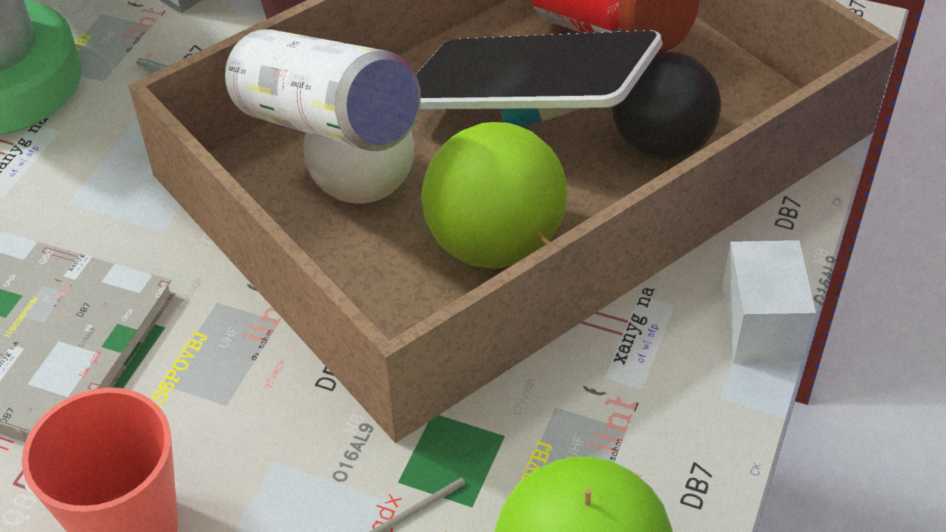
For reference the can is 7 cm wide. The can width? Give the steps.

Real size = 7.0 cm, as given
No estimate is needed, so the answer is 7.0 cm.
